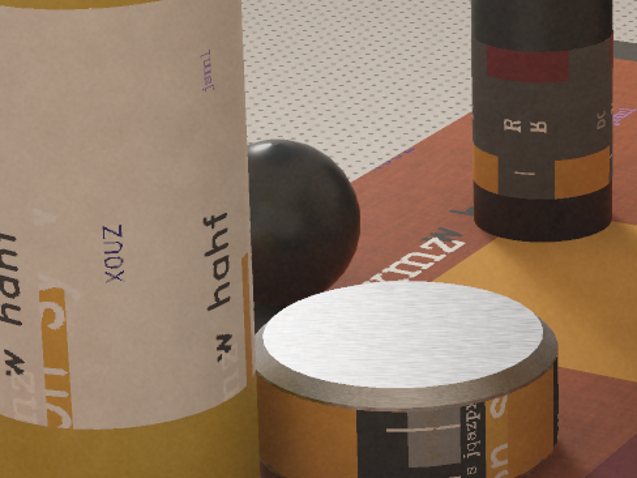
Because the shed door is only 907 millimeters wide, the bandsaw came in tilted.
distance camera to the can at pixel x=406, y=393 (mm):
794
